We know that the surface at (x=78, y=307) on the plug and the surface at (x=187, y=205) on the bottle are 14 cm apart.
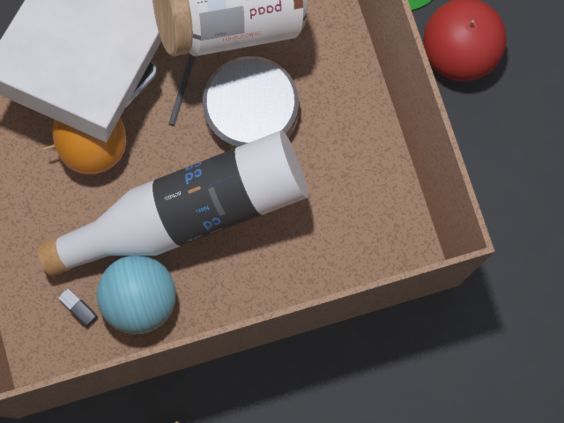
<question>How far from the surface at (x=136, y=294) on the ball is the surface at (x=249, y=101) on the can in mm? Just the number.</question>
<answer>194</answer>
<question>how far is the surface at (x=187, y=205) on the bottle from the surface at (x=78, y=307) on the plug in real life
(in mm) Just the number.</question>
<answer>140</answer>
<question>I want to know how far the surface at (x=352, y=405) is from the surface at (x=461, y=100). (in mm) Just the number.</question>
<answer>285</answer>
